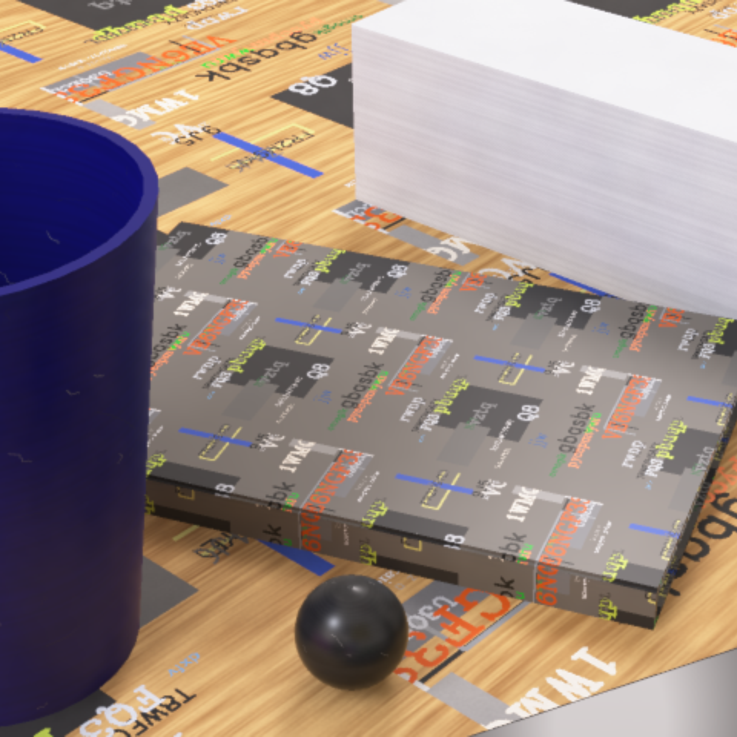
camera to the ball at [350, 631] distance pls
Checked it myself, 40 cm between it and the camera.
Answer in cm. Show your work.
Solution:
Distance = 40.0 cm, as given
No estimate is needed, so the answer is 40.0 cm.
